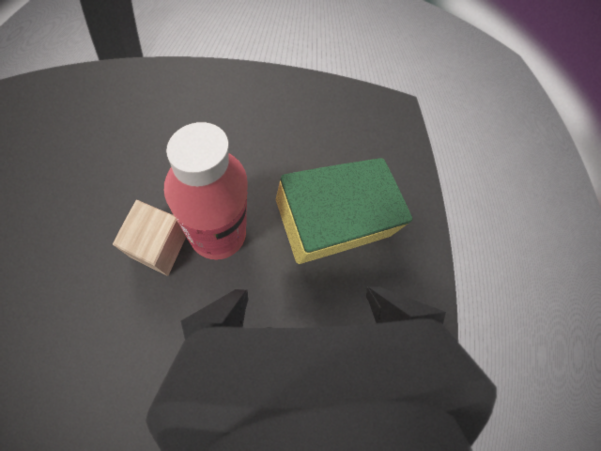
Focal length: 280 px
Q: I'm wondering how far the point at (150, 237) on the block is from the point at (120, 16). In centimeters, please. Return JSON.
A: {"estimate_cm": 162}
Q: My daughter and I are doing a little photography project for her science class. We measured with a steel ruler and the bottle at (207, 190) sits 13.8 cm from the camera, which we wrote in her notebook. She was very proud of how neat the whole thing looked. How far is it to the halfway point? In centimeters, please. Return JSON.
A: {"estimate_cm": 6.9}
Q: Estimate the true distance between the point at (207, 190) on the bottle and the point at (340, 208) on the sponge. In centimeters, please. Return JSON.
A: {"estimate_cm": 11.6}
